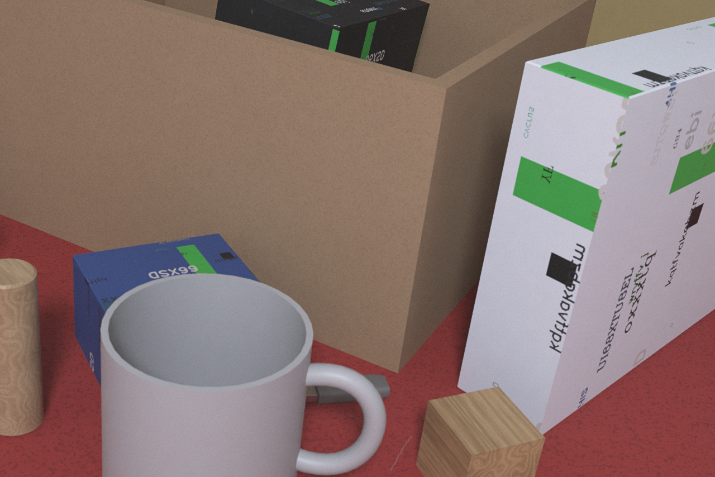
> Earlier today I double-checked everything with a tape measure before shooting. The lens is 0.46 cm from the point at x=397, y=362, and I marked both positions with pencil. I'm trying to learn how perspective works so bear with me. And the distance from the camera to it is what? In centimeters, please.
Roughly 52.3 cm. The 0.46 cm figure must have the wrong number or unit.
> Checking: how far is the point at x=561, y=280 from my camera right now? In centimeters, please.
About 45.1 cm.
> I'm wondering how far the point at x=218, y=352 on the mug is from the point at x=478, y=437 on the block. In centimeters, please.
About 13.2 cm.
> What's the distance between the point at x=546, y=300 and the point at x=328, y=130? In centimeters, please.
About 14.3 cm.
